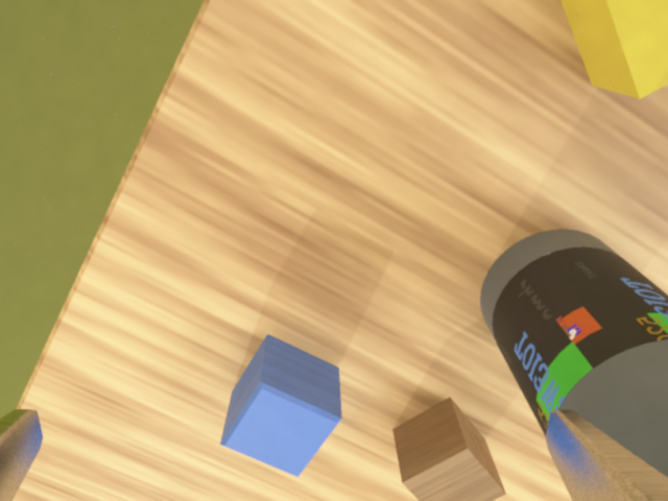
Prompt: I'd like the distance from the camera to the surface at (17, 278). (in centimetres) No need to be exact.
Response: 87

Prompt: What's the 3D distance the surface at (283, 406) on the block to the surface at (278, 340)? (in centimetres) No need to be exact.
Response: 3

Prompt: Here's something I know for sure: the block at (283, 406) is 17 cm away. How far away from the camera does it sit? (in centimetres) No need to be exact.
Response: 17

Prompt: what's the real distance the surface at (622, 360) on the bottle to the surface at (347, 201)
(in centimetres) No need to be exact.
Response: 9

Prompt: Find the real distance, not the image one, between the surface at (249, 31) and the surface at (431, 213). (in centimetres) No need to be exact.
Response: 8

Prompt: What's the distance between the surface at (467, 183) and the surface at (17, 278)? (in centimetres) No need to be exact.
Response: 88

